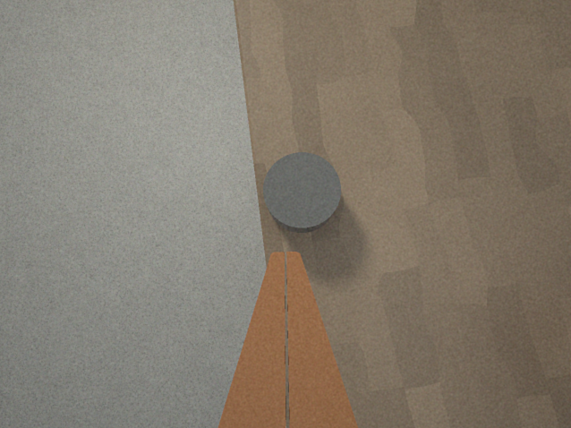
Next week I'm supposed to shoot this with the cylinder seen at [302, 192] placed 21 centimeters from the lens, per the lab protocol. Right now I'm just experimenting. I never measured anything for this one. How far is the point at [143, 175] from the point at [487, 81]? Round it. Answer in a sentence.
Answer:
A string stretched from the point at [143, 175] to the point at [487, 81] would measure 112 centimeters.
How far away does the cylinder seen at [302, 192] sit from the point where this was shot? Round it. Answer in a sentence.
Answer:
The depth at the cylinder seen at [302, 192] is 18 centimeters.
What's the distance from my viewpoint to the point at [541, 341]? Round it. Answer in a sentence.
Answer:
The point at [541, 341] has a depth from the camera of 18 centimeters.
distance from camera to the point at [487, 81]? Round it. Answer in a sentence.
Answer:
The point at [487, 81] sits 21 centimeters from the camera.
